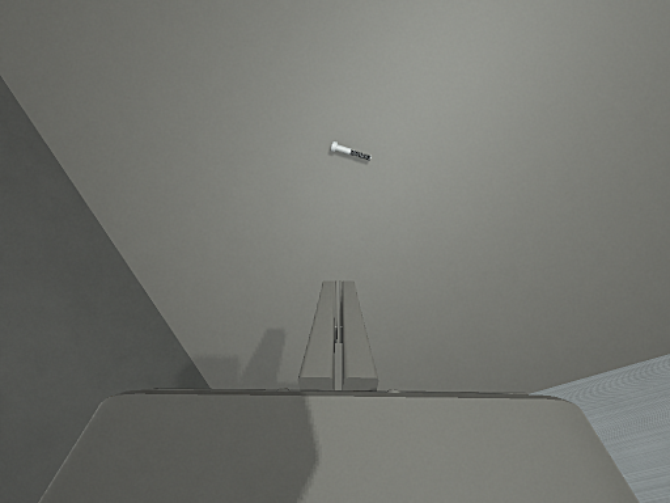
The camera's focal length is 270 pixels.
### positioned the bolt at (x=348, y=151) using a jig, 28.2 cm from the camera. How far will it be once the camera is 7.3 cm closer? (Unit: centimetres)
20.9

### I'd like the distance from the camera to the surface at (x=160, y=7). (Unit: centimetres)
26.6

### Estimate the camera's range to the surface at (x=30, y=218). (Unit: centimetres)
48

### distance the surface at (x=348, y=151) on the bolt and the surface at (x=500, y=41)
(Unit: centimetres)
17.2

